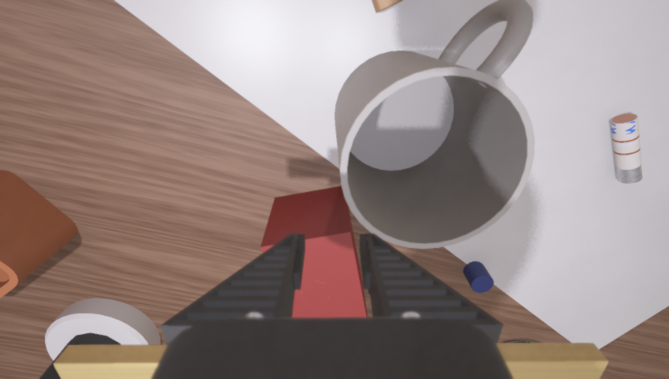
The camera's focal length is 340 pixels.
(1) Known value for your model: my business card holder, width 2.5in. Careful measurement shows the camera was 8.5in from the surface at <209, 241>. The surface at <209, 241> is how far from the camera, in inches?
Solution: The camera is 8.5in from the surface at <209, 241>.
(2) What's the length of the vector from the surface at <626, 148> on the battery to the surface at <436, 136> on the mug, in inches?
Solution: Straight line: 4.1in.
